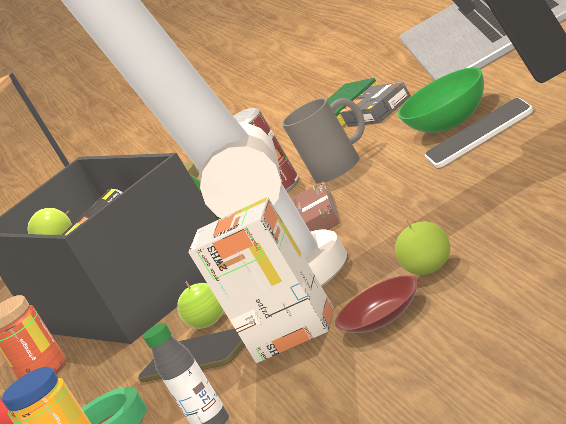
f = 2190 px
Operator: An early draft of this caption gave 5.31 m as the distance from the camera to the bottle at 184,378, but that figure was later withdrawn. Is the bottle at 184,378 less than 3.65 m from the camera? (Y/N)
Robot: Y
